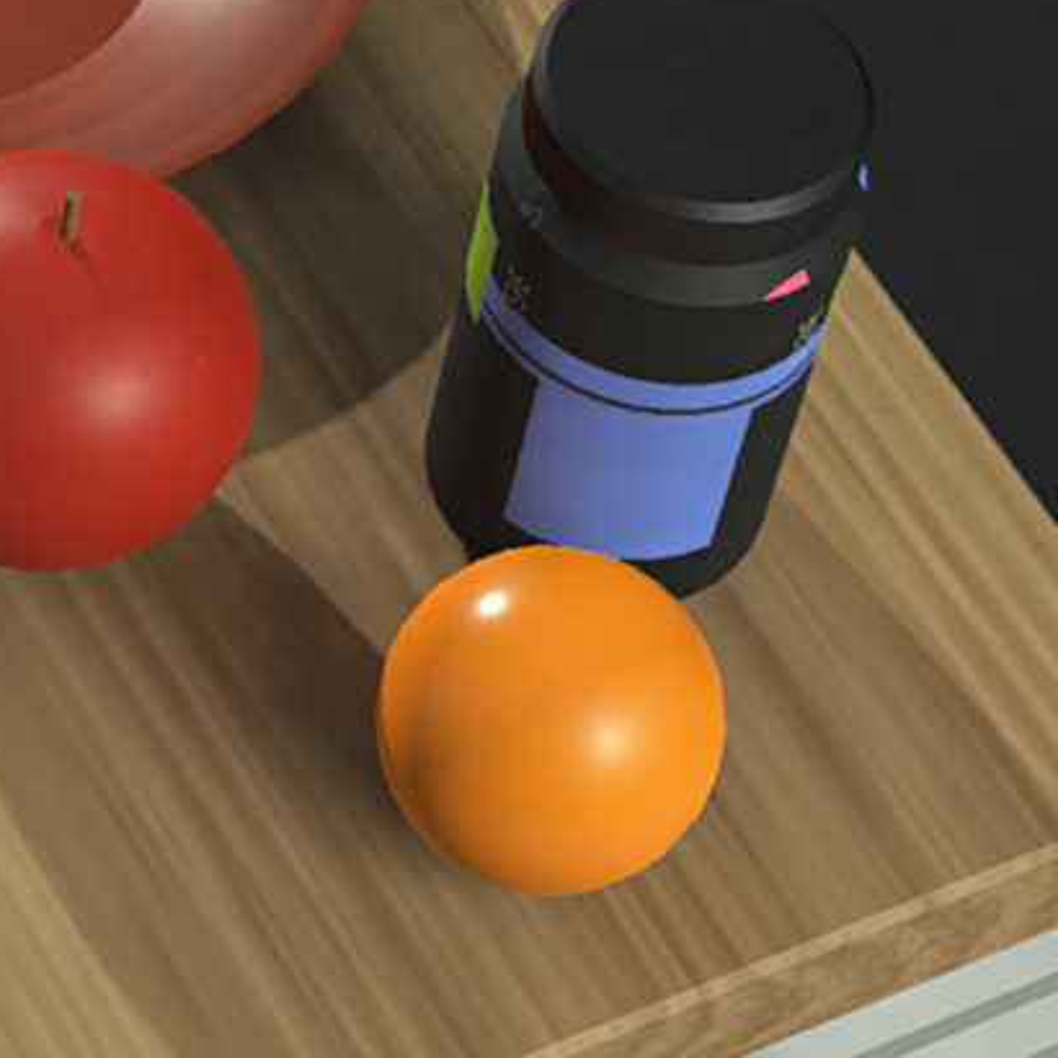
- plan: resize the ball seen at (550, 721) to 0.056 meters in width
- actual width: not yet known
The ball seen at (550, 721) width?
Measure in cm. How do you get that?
Distance ≈ 92.6 cm
Edge pixels: (378, 721), (723, 721)
Span in pixels = 723 − 378 = 345 px
Focal length ≈ 5750 px
Physical span = distance × span in pixels / focal length = 92.6 × 345 / 5750 = 5.6 cm
